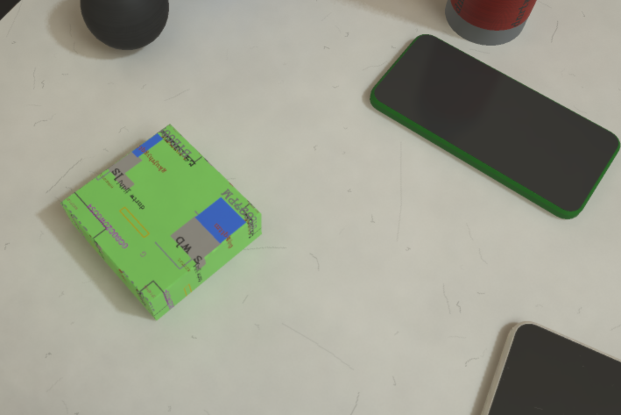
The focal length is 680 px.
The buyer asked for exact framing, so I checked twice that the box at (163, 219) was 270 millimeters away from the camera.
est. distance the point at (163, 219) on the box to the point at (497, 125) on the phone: 158 millimeters
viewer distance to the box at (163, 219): 270 millimeters
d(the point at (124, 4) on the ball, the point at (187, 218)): 106 millimeters
